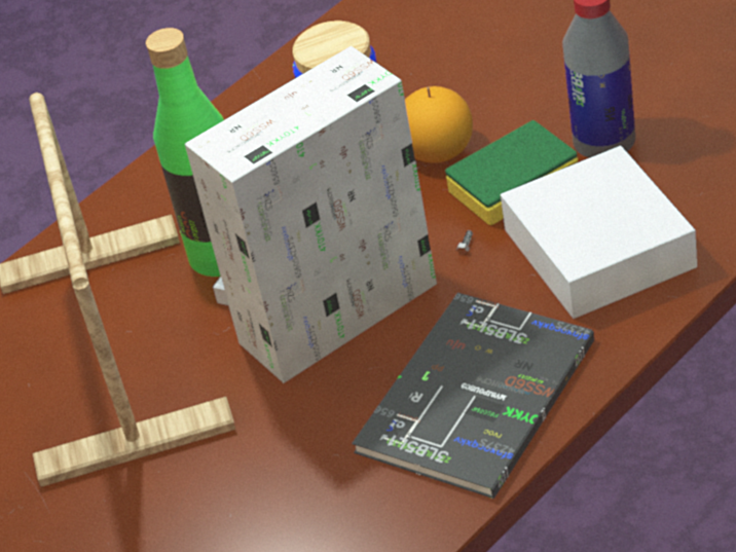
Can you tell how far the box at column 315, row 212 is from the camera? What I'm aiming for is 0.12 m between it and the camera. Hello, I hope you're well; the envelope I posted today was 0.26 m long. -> 1.58 m
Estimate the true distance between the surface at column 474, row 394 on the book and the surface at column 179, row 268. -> 0.32 m
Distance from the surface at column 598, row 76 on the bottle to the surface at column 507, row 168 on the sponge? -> 0.11 m
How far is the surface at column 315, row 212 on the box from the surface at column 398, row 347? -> 0.15 m
